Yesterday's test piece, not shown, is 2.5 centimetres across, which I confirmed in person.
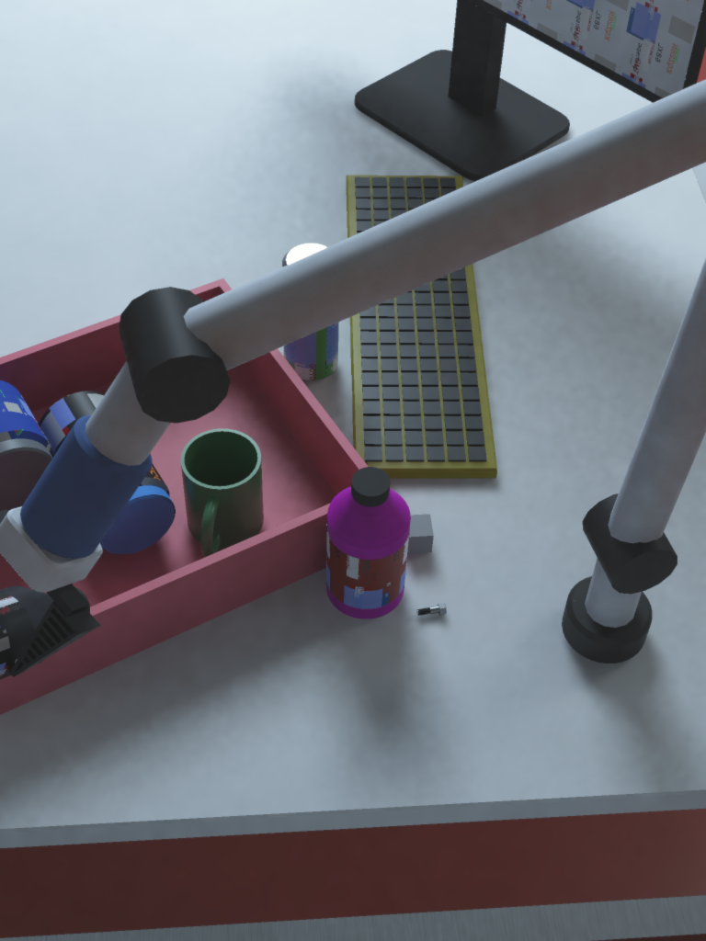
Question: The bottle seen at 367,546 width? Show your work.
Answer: Distance ≈ 107.3 cm
Endpoints: (326, 541), (407, 544)
Span in the image = √((407 - 326)² + (544 - 541)²) = 81 px
Focal length ≈ 1340 px
Real span = distance × span in the image / focal length = 107.3 × 81 / 1340 = 6.5 cm
